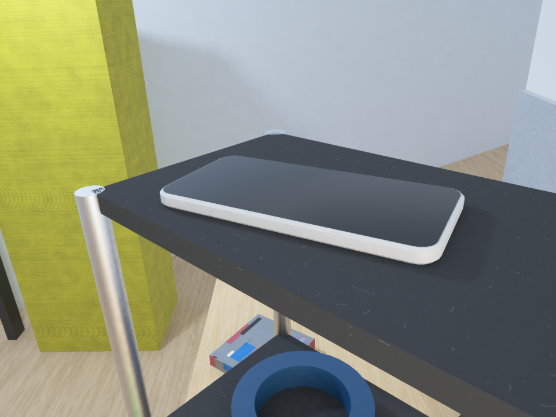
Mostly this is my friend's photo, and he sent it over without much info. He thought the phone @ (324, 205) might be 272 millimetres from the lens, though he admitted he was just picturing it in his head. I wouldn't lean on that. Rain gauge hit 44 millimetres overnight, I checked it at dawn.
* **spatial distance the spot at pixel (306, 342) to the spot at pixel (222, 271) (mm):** 584
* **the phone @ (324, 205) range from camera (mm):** 227
